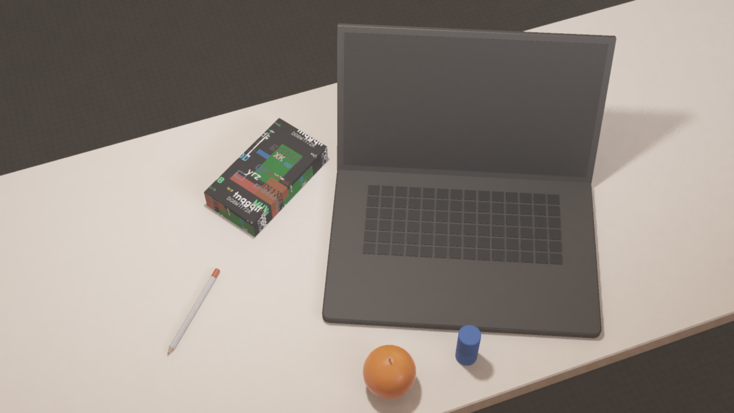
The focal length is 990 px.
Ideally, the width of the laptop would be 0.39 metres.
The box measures 0.09 metres across.
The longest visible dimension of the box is 0.17 metres.
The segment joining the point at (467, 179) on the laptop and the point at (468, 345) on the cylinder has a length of 0.28 metres.
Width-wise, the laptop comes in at 0.35 metres.
